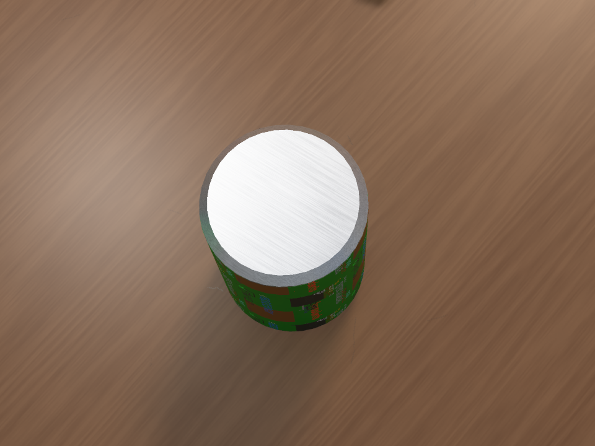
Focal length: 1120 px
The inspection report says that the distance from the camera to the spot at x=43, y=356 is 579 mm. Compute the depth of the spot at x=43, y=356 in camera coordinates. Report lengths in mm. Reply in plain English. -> It's 579 mm.
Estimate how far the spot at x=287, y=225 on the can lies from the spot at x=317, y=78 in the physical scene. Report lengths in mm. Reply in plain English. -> Straight line: 161 mm.
